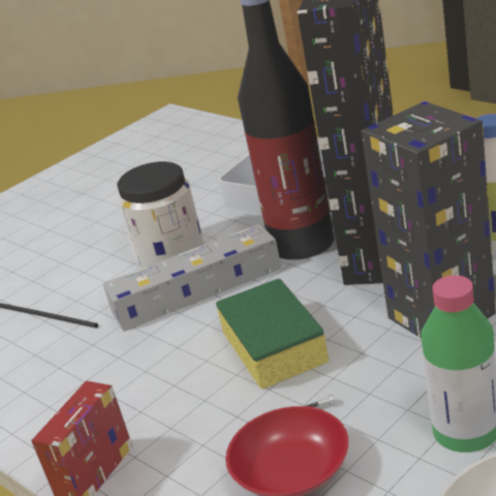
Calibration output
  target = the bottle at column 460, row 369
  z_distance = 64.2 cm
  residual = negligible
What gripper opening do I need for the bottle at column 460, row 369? 4.8 cm
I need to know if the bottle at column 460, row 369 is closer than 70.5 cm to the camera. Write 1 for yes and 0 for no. 1
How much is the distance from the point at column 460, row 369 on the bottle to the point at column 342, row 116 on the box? 25.6 cm
